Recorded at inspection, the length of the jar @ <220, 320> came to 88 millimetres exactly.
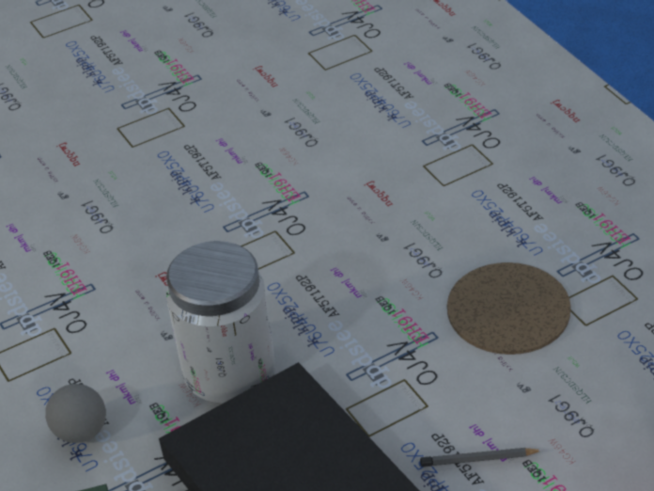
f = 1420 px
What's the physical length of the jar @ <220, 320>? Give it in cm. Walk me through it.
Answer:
Actual span ~ 8.8 cm, as given
No estimate is needed, so the answer is 8.8 cm.
